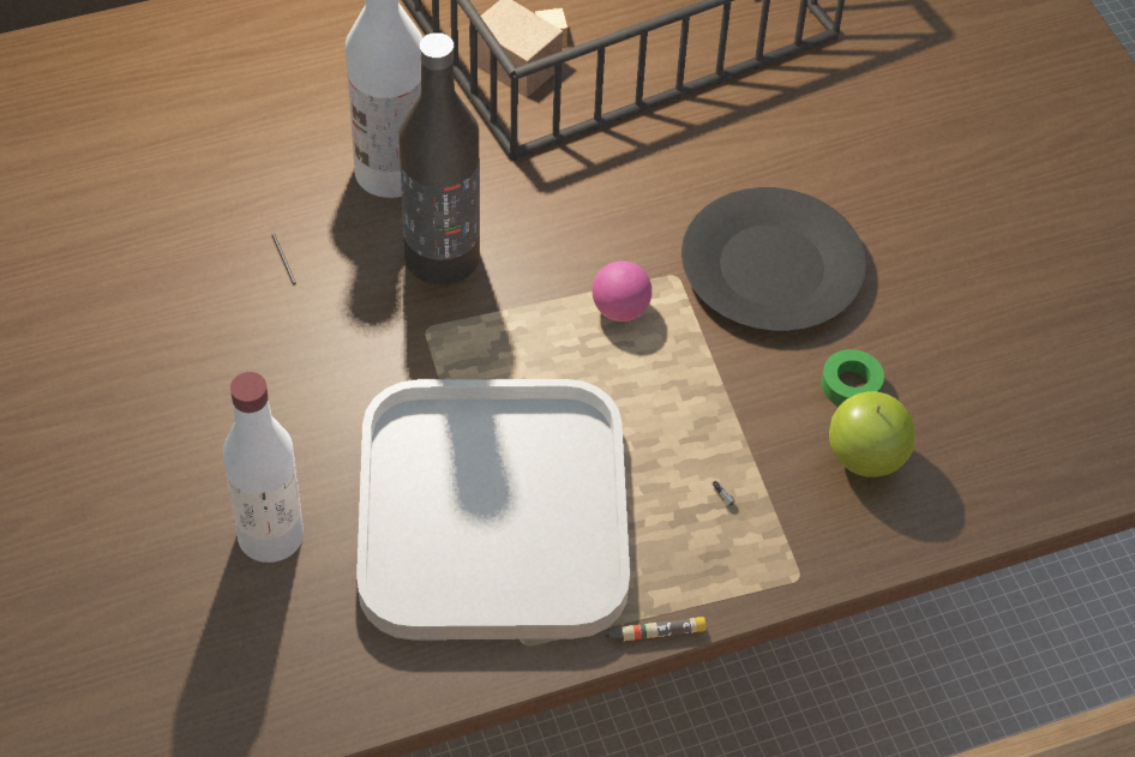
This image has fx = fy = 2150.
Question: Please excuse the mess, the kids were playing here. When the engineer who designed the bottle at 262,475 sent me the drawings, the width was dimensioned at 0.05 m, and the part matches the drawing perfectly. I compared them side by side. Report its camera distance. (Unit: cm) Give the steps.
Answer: True size ≈ 5.0 cm (your figure)
Edges: (227, 472), (294, 461)
Size in the image = √((294 - 227)² + (472 - 461)²) = 68 px
Depth = focal length · true size / size in the image = 2150 · 5.0 / 68 = 158.1 cm
